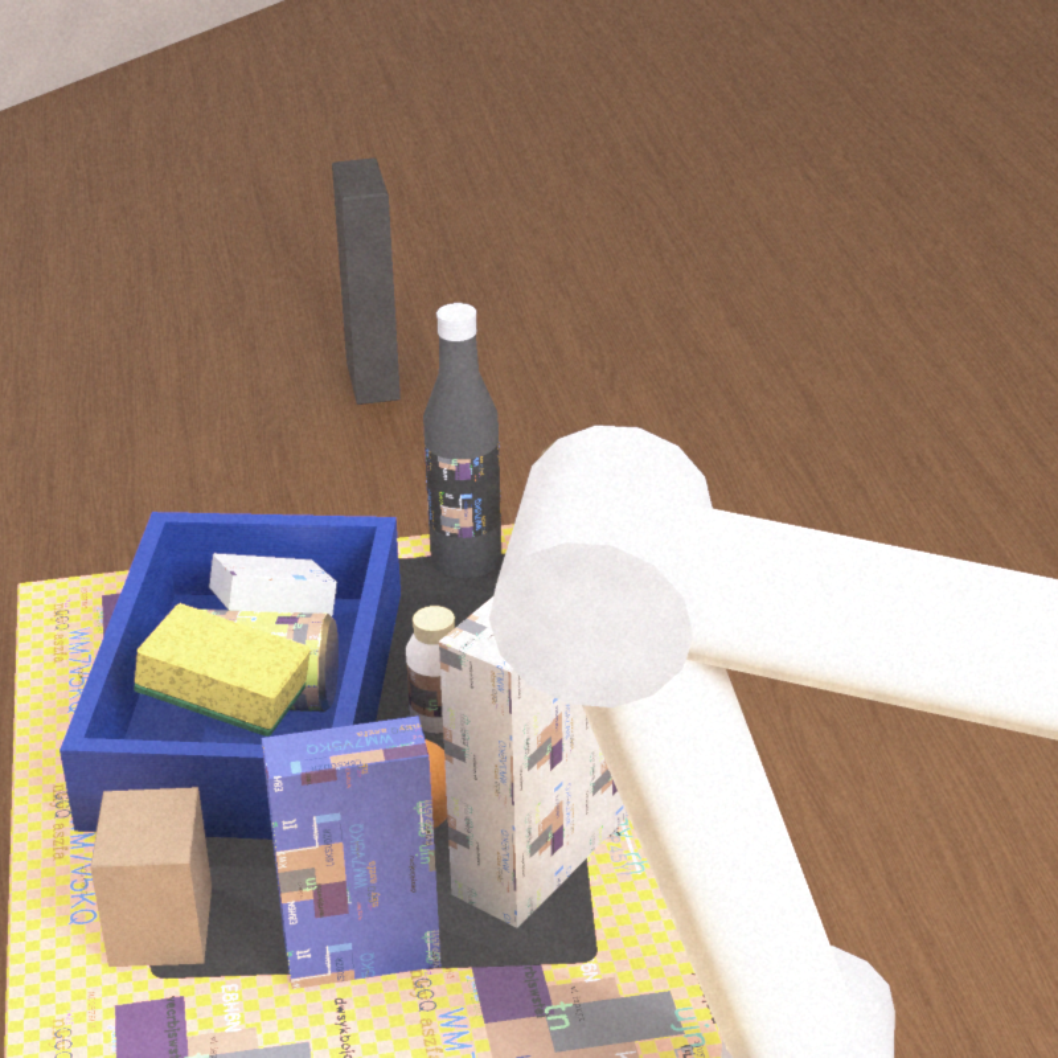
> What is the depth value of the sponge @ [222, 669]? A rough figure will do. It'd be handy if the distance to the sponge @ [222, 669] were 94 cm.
143 cm
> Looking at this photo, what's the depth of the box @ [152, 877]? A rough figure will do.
130 cm
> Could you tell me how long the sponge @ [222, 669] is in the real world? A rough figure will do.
12 cm
